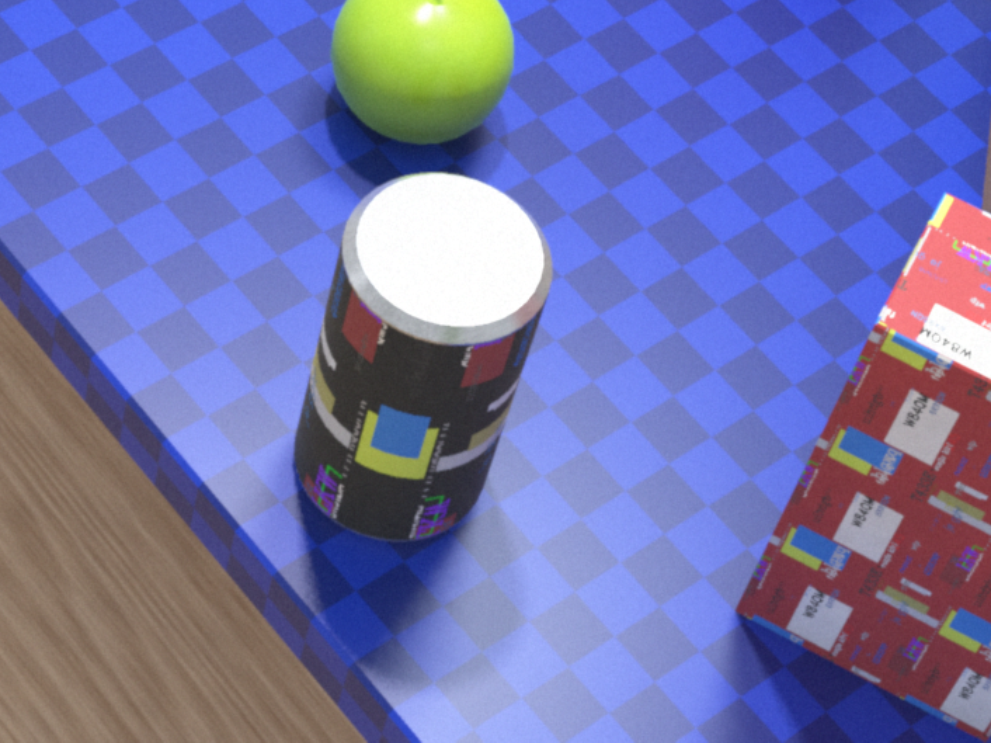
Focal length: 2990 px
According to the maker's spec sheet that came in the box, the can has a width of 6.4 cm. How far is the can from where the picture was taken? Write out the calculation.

Real size = 6.4 cm, as given
Endpoints: (320, 332), (519, 382)
Apparent size = sqrt((519 - 320)^2 + (382 - 332)^2) = 205 px
Depth = focal length * real size / apparent size = 2990 * 6.4 / 205 = 93.3 cm
